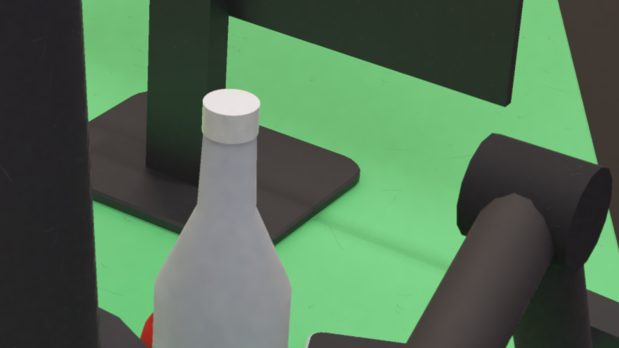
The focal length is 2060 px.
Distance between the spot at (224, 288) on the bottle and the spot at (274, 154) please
540 mm
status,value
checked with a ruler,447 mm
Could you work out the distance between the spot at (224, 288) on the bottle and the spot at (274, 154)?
447 mm
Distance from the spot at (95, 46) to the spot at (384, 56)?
344 mm
